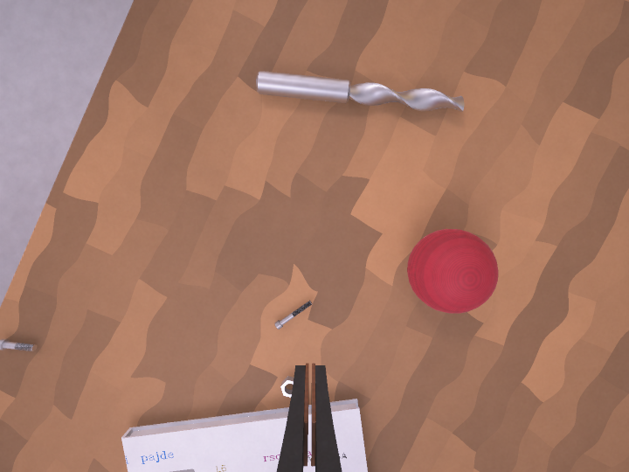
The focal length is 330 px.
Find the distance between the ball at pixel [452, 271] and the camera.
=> 14.8 centimeters
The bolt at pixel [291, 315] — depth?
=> 18.8 centimeters
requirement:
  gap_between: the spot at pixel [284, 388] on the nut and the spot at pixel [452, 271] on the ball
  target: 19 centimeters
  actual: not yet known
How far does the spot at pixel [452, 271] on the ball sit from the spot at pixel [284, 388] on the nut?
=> 11.6 centimeters
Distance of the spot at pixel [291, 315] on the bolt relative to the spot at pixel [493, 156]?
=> 14.6 centimeters
